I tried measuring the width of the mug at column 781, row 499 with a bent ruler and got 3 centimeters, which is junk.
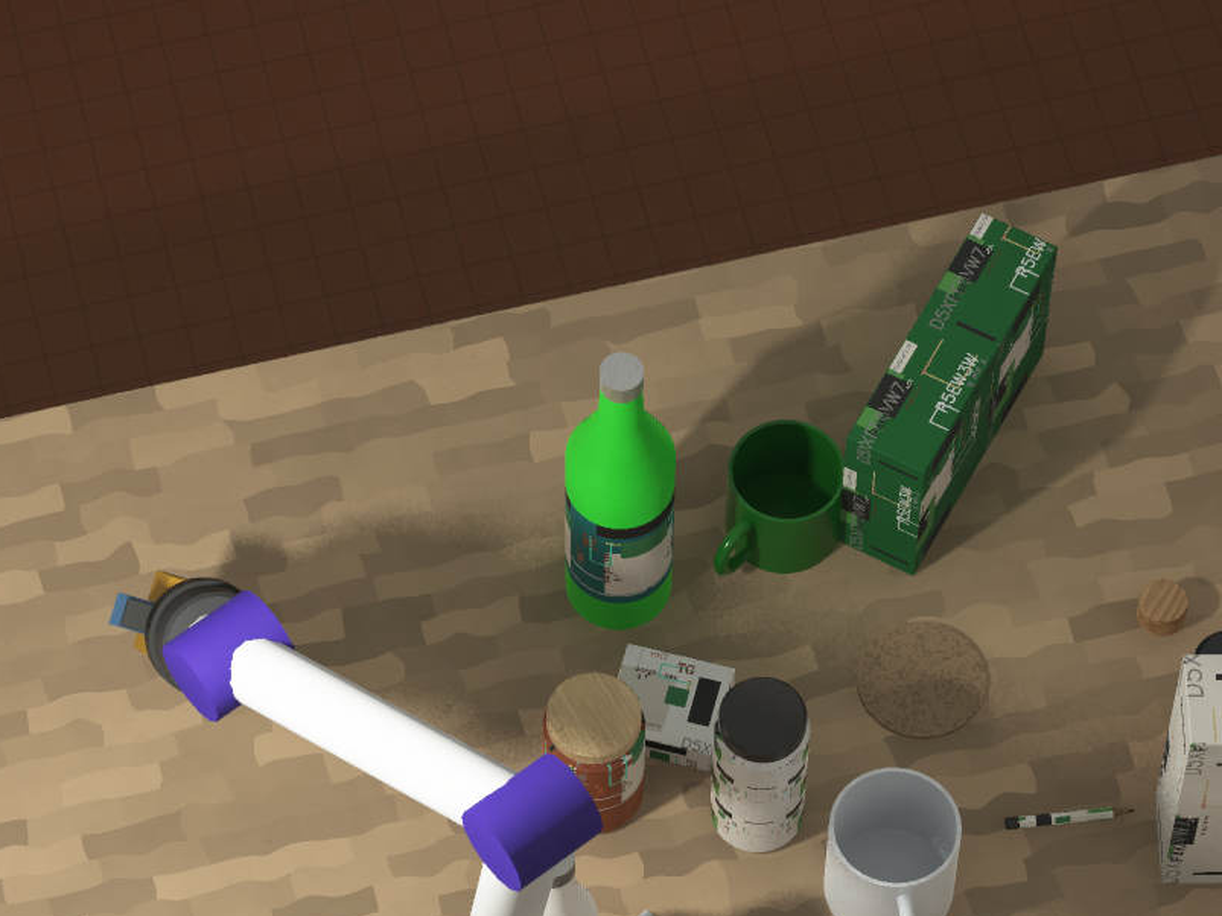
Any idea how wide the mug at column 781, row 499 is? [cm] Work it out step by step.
Distance from the camera ≈ 411.0 cm
Opposite edges: (727, 495), (841, 505)
Apparent span = √((841 - 727)² + (505 - 495)²) = 114 px
Focal length ≈ 5820 px
Actual span = distance from the camera · apparent span / focal length = 411.0 · 114 / 5820 = 8.1 cm
